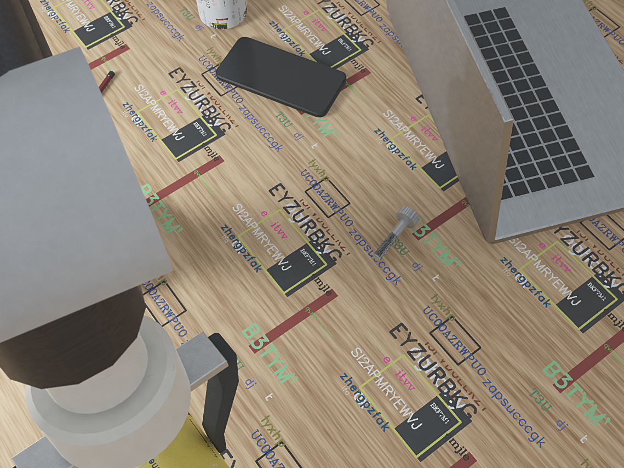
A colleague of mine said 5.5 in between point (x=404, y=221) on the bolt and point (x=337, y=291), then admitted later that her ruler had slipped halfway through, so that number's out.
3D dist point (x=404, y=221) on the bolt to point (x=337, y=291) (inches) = 4.1
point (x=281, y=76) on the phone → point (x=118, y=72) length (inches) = 7.9
